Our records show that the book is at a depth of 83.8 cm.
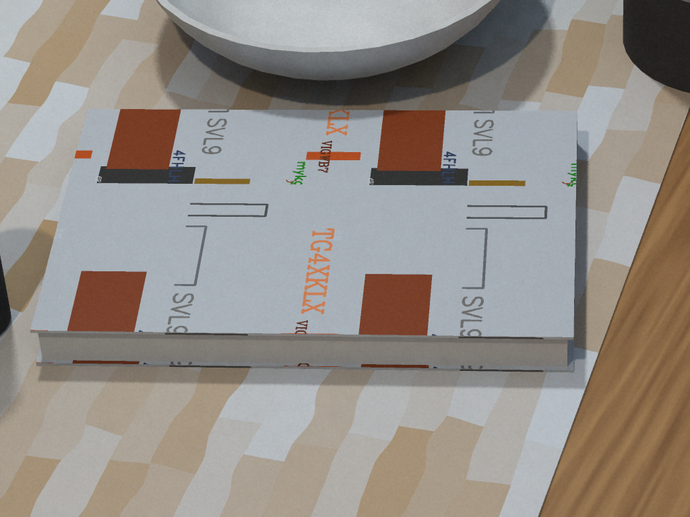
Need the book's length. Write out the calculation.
Depth ≈ 83.8 cm, as given
Opposite edges: (54, 234), (575, 241)
Span in the image = √((575 - 54)² + (241 - 234)²) = 521 px
Focal length ≈ 2580 px
Real span = depth · span in the image / focal length = 83.8 · 521 / 2580 = 16.9 cm
